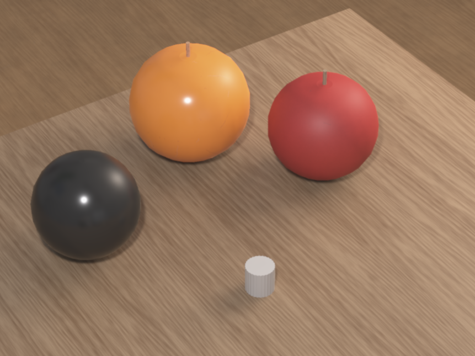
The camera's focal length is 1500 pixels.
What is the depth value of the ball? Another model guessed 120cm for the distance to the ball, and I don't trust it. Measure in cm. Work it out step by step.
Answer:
Real size ≈ 6.6 cm
Edge pixels: (47, 243), (125, 165)
Size in the image = √((125 − 47)² + (243 − 165)²) = 110 px
Distance from the camera = focal length × real size / size in the image = 1500 × 6.6 / 110 = 90.0 cm
